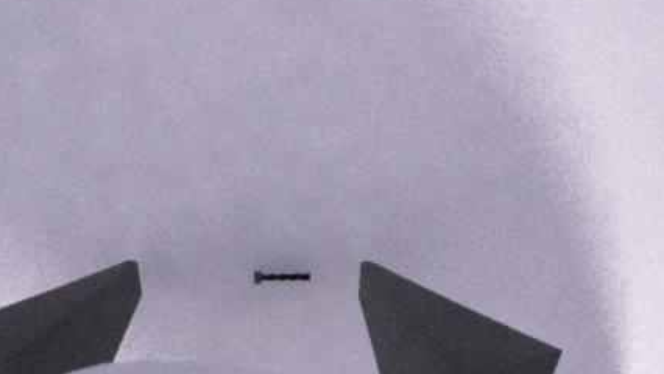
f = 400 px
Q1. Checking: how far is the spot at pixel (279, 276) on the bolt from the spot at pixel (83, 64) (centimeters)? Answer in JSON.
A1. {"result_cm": 10.1}

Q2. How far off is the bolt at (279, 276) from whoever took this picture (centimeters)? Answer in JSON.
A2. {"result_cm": 13.4}

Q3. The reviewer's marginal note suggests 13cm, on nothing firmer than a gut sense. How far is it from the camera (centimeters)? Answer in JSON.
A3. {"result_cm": 13.4}

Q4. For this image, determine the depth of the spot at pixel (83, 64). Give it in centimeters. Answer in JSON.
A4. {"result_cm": 11.1}

